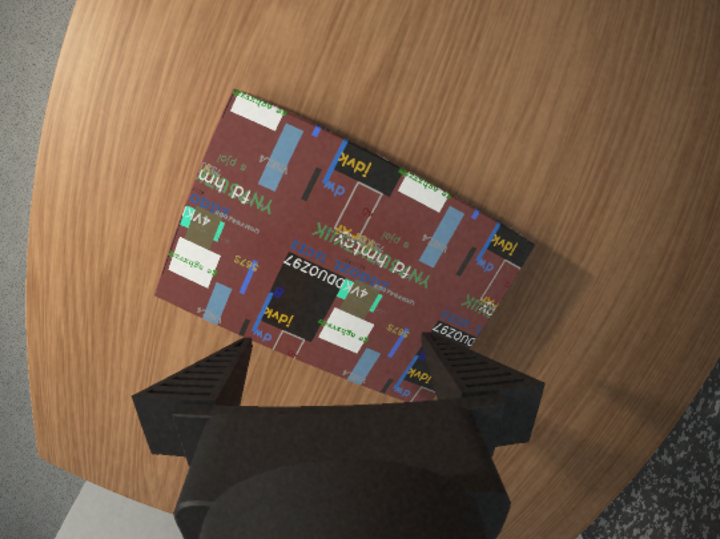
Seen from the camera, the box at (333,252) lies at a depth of 20.7 centimetres.
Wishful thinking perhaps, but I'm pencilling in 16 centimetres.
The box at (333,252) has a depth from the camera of 20.7 centimetres.
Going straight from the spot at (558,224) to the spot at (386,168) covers 12.6 centimetres.
